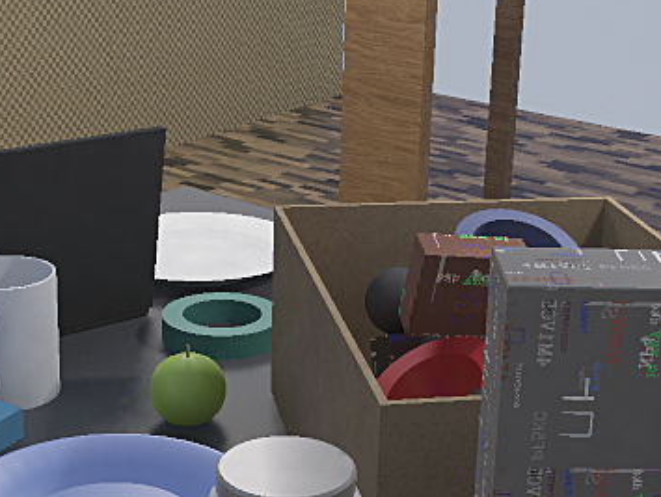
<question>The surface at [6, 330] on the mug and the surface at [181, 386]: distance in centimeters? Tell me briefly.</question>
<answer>Roughly 15.4 centimeters in a straight line.</answer>
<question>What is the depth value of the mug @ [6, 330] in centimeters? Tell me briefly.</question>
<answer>It's 115.8 centimeters away.</answer>
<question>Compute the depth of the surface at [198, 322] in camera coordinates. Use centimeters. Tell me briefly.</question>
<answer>I'd estimate 137.8 centimeters.</answer>
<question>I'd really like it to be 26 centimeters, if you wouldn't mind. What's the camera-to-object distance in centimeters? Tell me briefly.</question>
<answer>About 137.8 centimeters.</answer>
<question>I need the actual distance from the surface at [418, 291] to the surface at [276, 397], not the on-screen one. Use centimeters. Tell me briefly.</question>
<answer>Around 24.4 centimeters.</answer>
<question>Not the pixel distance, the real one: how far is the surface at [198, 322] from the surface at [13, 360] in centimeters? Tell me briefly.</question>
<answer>Around 24.9 centimeters.</answer>
